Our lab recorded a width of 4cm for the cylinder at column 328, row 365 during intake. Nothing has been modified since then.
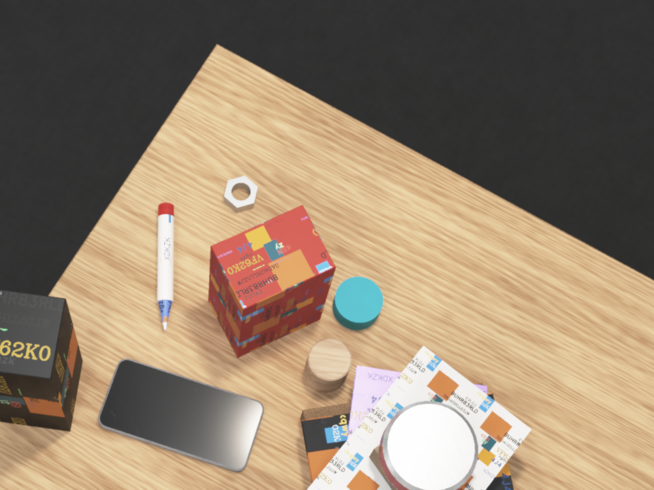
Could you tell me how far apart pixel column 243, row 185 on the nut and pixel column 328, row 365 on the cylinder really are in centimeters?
It comes to 21cm.
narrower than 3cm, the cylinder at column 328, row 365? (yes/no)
No
